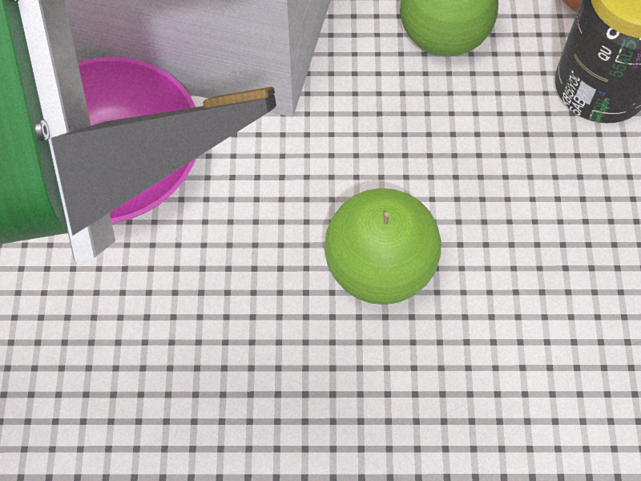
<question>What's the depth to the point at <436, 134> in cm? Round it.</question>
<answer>65</answer>
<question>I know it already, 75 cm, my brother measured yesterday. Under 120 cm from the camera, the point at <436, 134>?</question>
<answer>Yes</answer>
